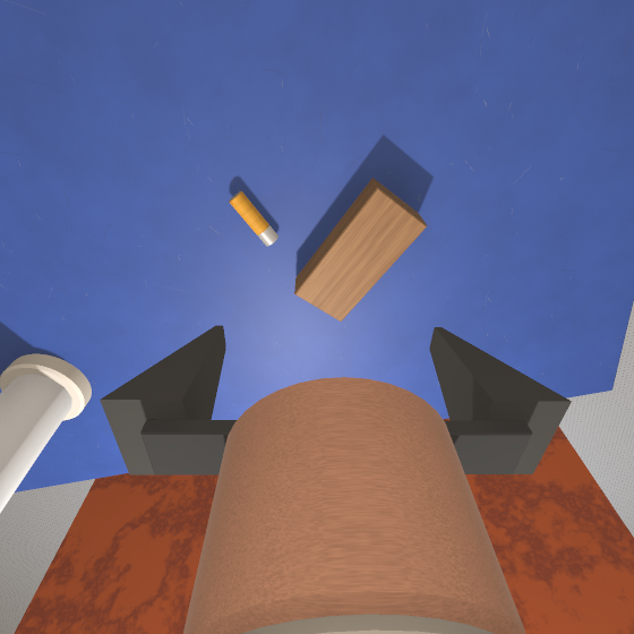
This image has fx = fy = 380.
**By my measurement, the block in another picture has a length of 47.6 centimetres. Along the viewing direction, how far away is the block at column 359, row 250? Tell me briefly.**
That's 32.3 centimetres.

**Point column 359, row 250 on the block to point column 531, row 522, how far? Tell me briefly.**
Somewhere around 49.7 centimetres.

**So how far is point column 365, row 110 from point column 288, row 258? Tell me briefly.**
I'd say 14 centimetres.

